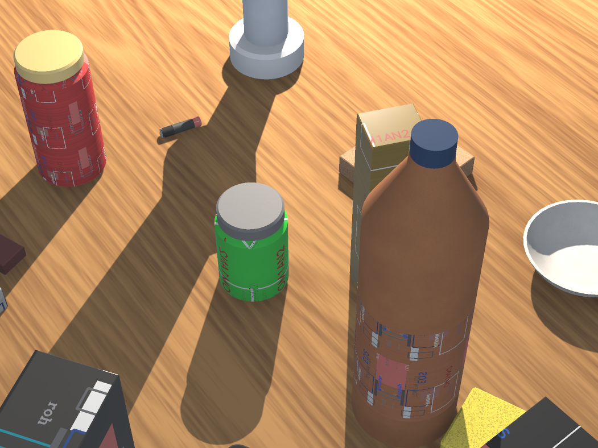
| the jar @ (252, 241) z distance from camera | 96 cm |
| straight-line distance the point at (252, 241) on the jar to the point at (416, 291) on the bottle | 23 cm |
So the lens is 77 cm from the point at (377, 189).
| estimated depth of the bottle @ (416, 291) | 77 cm |
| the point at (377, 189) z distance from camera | 77 cm |
